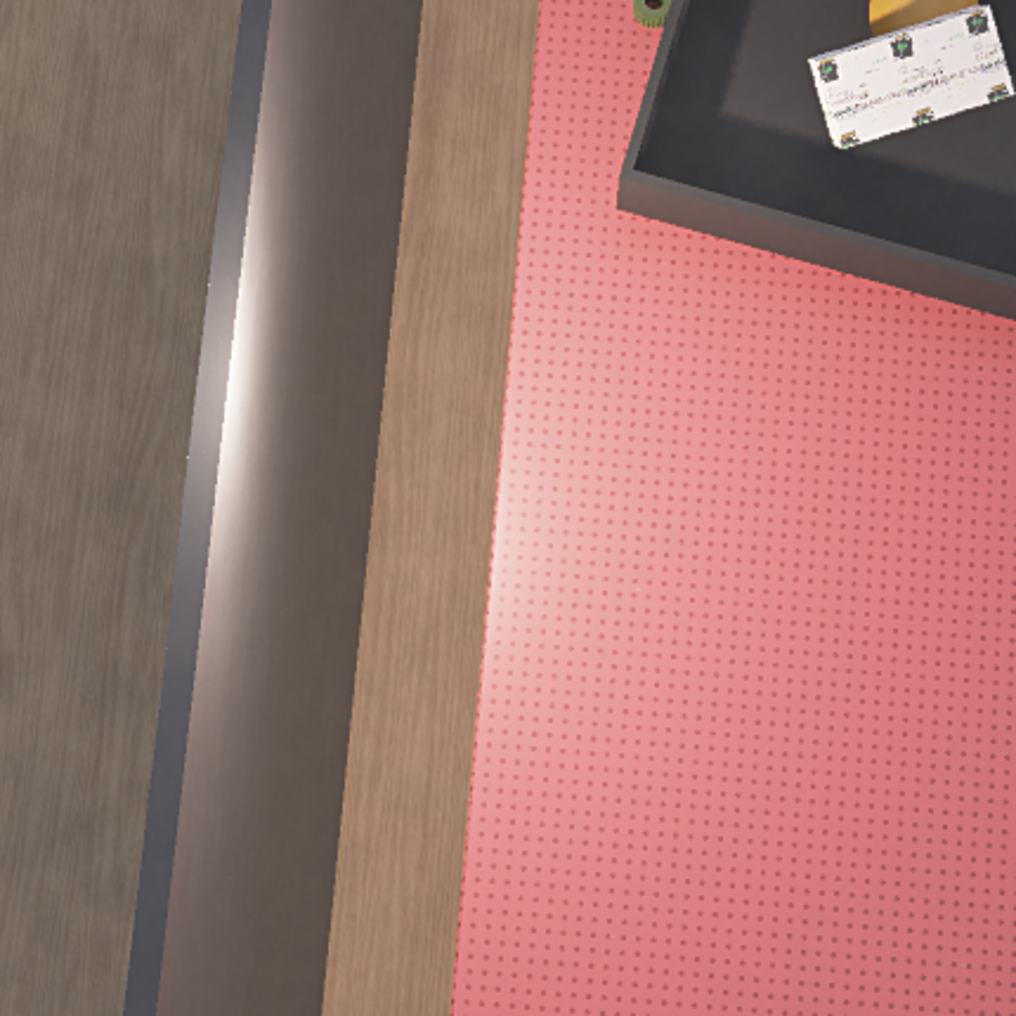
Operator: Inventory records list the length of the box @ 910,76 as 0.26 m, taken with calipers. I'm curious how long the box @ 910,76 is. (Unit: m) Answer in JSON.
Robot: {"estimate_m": 0.26}
